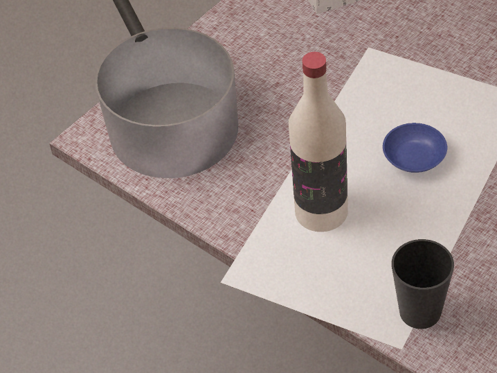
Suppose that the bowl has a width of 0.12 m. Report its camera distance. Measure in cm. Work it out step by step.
Actual size ≈ 12.0 cm (as stated)
Edges: (383, 147), (446, 147)
Size in the image = 446 - 383 = 63 px
Focal length ≈ 1310 px
Distance = focal length · actual size / size in the image = 1310 · 12.0 / 63 = 249.5 cm
